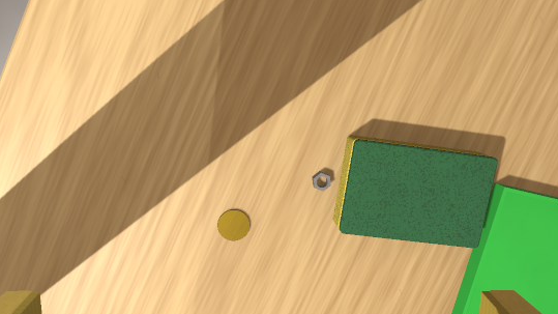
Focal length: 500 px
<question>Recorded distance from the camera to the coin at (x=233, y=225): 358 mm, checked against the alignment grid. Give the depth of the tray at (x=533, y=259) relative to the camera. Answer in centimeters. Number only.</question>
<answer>38.9</answer>
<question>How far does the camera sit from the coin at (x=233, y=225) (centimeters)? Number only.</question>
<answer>35.8</answer>
